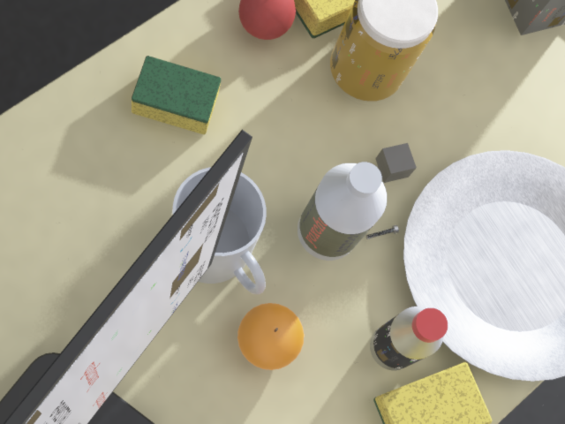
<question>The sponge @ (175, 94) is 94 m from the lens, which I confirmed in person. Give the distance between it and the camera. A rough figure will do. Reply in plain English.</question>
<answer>Roughly 94 cm. The 94 m figure must have the wrong number or unit.</answer>
